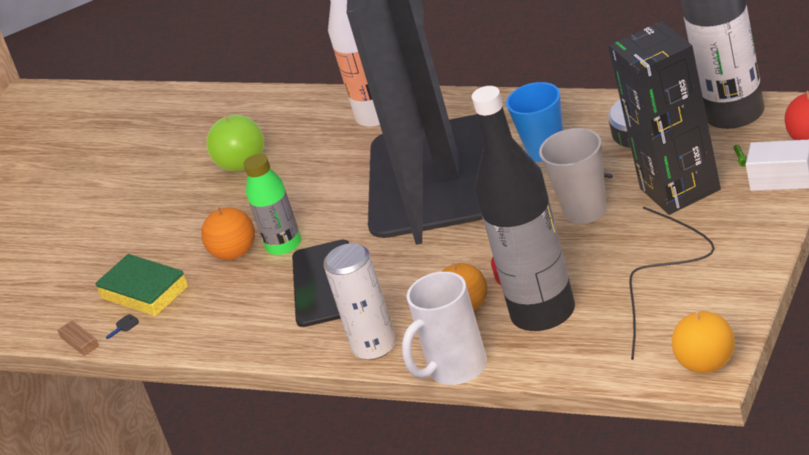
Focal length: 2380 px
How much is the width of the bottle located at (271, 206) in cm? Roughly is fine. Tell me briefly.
5 centimeters
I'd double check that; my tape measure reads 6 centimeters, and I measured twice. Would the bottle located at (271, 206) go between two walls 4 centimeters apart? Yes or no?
No.
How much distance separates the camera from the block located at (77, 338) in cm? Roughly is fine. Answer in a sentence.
The depth is 380 centimeters.
